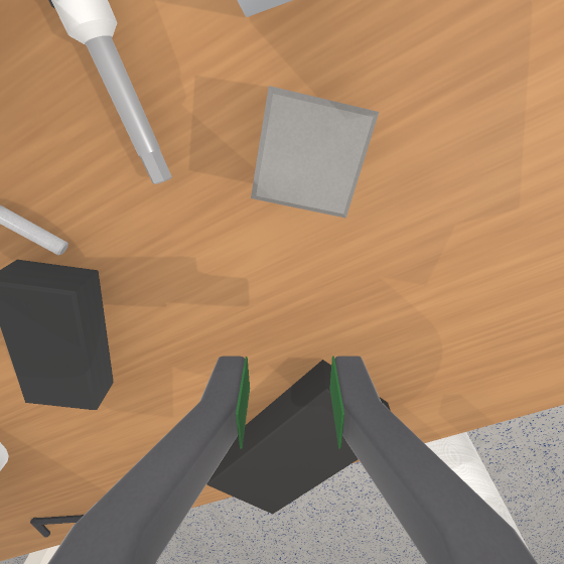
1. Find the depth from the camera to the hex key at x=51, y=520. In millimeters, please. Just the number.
244
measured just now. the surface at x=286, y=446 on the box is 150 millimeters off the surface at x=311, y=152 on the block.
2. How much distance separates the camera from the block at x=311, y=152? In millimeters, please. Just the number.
96
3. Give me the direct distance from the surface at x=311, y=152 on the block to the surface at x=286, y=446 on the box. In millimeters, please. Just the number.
150
